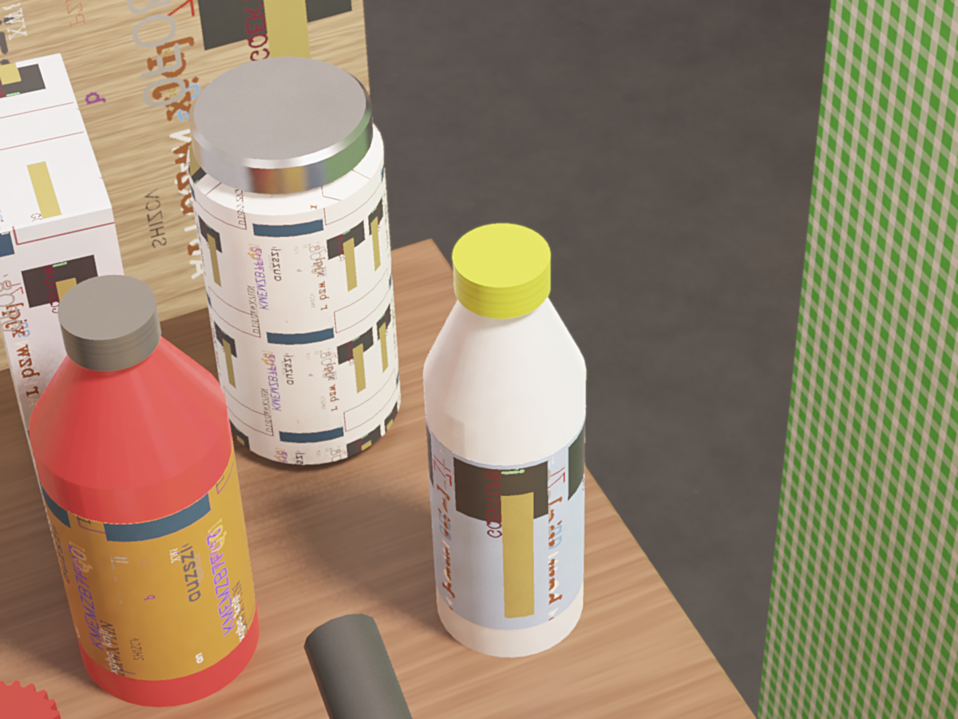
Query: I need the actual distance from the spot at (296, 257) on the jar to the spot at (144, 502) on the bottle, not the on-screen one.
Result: about 11.7 cm
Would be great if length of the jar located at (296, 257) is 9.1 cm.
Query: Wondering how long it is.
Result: about 15.6 cm
